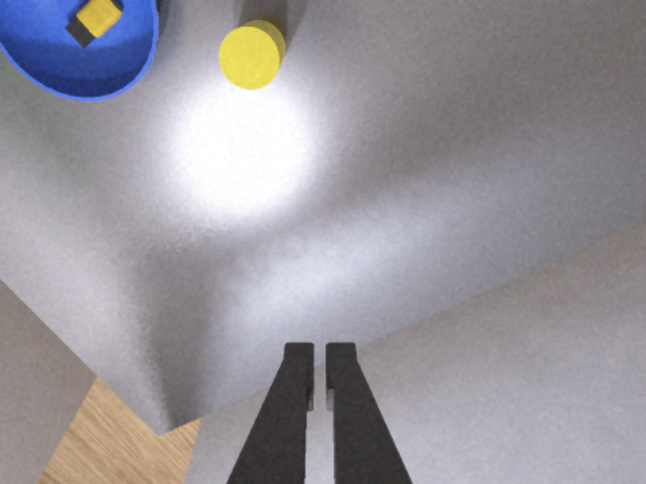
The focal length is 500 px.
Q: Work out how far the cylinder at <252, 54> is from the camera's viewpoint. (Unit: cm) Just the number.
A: 37.6
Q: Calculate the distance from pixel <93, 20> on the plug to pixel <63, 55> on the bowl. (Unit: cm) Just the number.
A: 4.5
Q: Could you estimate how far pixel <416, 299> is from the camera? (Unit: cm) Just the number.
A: 56.6
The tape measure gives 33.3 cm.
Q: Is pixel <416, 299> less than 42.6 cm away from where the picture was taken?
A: Yes
